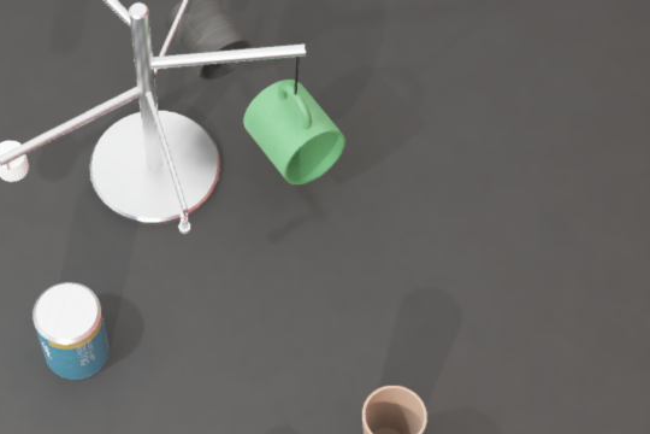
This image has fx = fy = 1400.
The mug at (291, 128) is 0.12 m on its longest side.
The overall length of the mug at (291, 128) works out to 0.12 m.
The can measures 0.07 m across.
